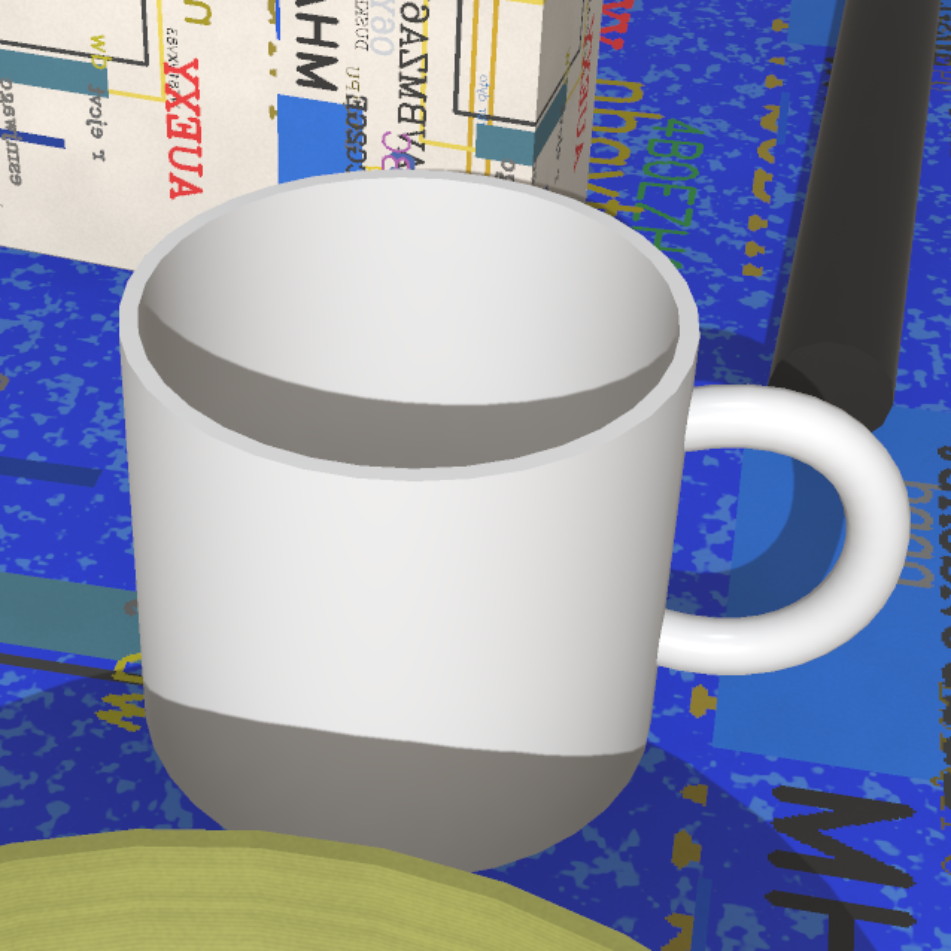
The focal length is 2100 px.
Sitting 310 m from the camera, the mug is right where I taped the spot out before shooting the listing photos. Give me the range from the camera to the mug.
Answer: 310 m can't be right. It looks like about 306 millimeters.
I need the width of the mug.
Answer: About 121 millimeters.
